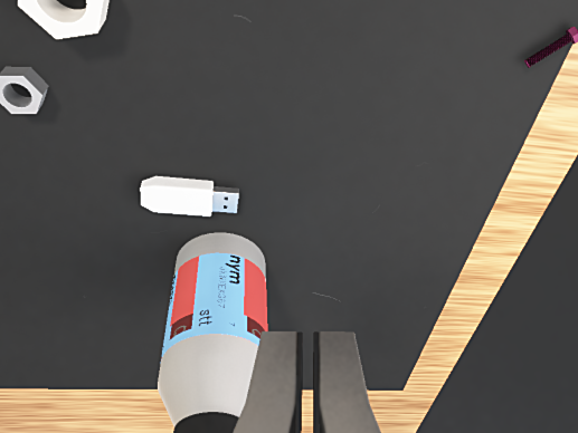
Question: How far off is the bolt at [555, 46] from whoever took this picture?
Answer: Approximately 20.5 cm.

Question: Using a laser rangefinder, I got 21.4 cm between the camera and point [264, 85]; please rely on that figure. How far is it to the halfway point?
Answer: 10.7 cm.

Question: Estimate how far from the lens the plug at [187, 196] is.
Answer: Approximately 23.8 cm.

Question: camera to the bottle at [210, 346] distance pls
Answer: Approximately 21.3 cm.

